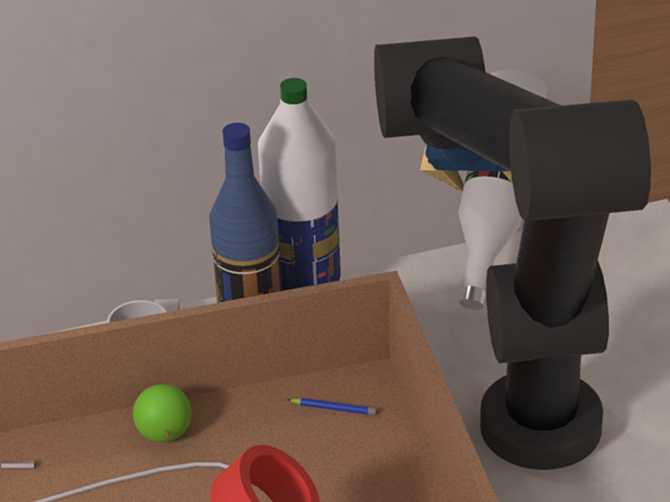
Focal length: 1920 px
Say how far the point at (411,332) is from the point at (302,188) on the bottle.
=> approx. 0.2 m
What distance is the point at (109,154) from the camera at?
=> approx. 2.5 m
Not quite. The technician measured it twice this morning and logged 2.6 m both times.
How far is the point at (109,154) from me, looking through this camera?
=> 2.6 m
